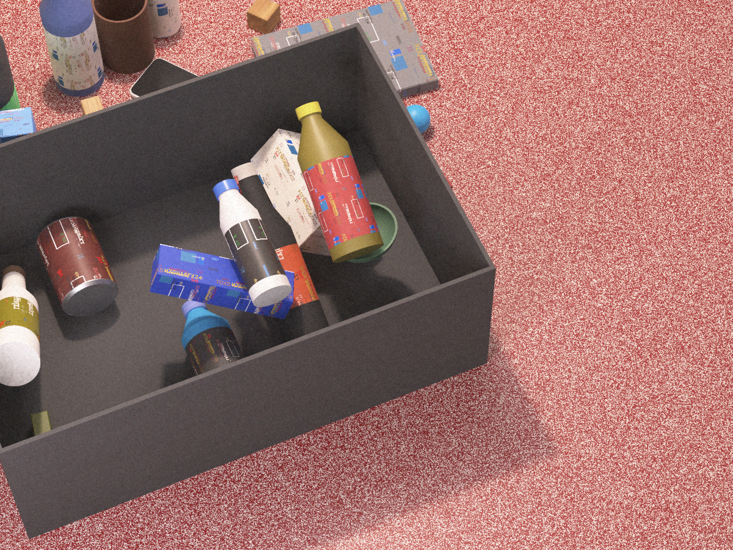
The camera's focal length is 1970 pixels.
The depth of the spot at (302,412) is 2.36m.
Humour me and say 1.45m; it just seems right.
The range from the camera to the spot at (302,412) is 2.36m.
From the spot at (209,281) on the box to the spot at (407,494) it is 0.35m.
